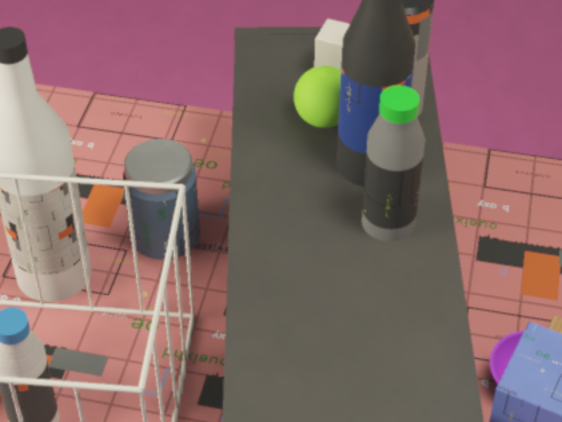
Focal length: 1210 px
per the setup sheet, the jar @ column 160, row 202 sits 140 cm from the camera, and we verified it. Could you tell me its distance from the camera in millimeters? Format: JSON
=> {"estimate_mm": 1400}
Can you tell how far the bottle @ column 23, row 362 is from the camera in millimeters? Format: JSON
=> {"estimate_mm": 1211}
